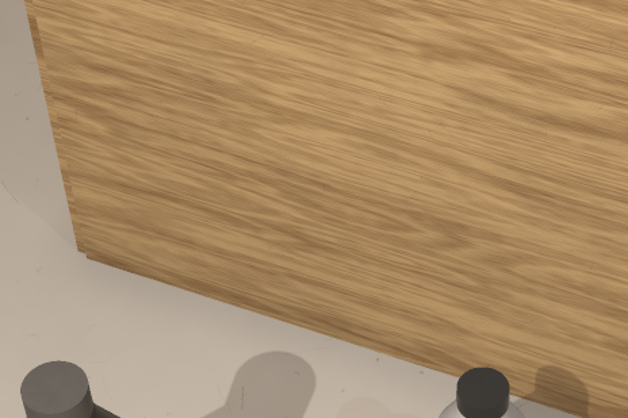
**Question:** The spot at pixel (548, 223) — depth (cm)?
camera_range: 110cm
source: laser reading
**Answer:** 110cm, as you mentioned.

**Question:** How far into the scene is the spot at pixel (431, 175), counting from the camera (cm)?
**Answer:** 111.6cm.

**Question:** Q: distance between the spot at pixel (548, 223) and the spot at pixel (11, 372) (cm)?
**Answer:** Straight line: 39.1cm.

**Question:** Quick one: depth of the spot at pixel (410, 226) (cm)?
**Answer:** Depth: 115.6cm.

